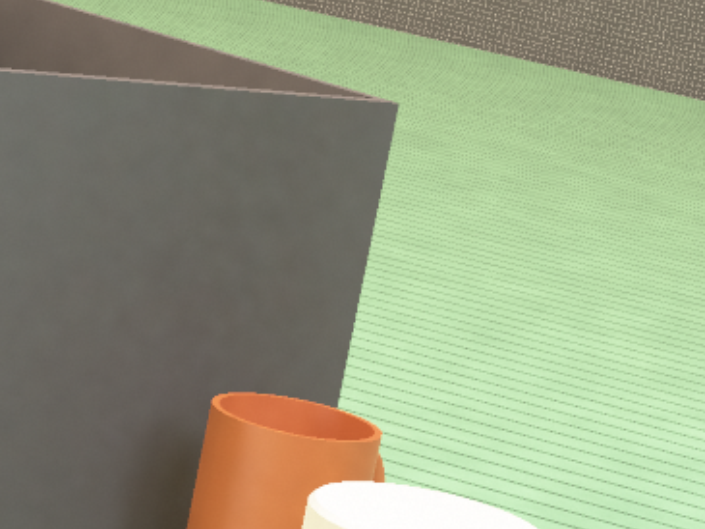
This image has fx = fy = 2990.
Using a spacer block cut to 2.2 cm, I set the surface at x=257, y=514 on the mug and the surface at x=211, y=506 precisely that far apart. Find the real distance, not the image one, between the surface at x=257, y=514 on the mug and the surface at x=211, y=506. 2.2 cm.
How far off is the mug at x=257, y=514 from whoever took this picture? About 117.2 cm.
